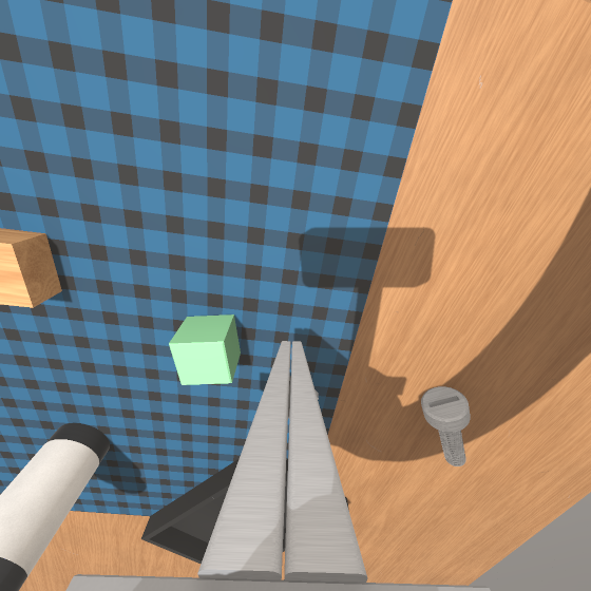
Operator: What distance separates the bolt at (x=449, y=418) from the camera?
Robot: 18.7 cm
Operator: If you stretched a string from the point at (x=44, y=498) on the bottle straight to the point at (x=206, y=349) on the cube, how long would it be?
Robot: 15.9 cm
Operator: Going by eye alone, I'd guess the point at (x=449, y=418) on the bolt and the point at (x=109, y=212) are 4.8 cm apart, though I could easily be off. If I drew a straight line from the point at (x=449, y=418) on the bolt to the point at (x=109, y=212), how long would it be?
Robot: 24.7 cm
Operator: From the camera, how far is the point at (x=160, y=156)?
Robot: 14.1 cm
